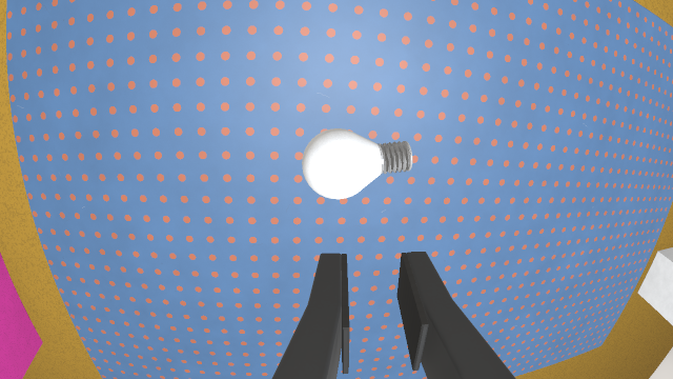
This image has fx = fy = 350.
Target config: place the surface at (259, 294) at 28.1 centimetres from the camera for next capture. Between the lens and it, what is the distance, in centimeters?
~35.1 centimetres
